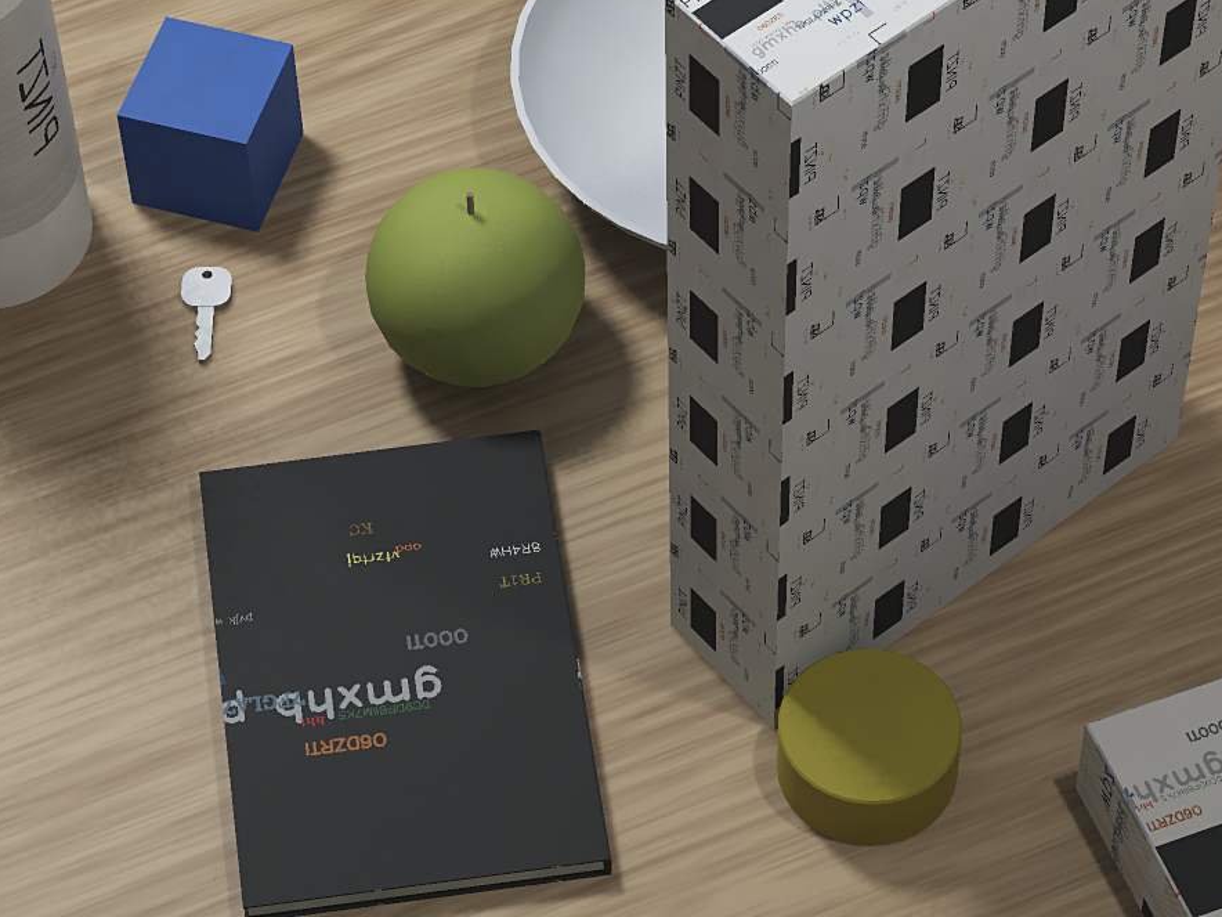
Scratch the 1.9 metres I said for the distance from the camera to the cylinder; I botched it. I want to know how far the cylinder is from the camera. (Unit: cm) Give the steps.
Real size ≈ 6.1 cm
Edge pixels: (777, 746), (960, 746)
Size in pixels = 960 - 777 = 183 px
Focal length ≈ 4010 px
Depth = focal length · real size / size in pixels = 4010 · 6.1 / 183 = 133.7 cm
